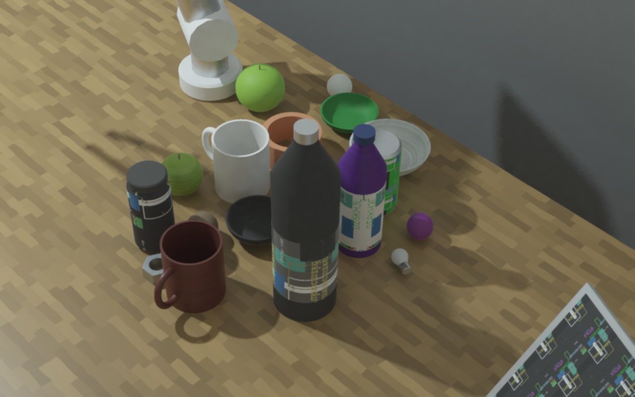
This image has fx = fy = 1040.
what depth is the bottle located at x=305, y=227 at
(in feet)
4.2

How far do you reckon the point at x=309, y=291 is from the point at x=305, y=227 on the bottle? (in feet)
0.4

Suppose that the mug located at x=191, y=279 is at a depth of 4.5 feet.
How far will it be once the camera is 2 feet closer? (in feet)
2.5

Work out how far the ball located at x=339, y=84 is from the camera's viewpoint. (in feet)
5.7

